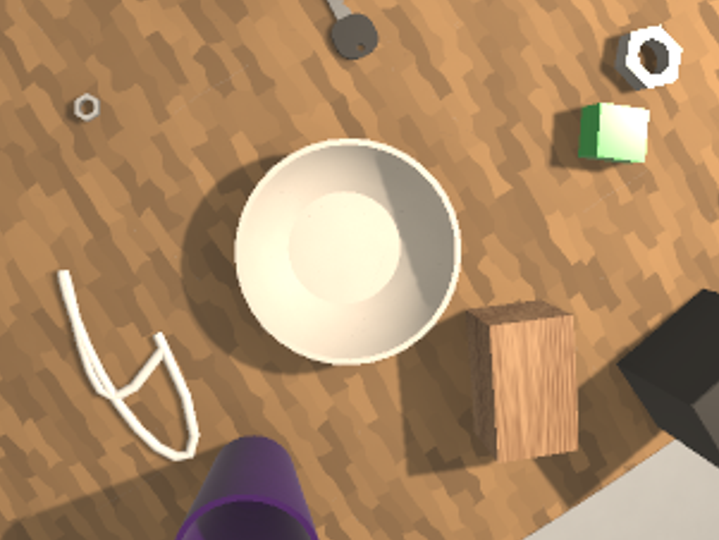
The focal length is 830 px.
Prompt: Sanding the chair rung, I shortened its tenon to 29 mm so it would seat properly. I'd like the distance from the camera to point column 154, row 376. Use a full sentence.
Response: In camera coordinates, point column 154, row 376 has a depth of 439 mm.

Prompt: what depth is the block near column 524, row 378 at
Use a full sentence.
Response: The block near column 524, row 378 is at a depth of 405 mm.

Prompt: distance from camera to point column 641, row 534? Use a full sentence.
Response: The depth of point column 641, row 534 is 1389 mm.

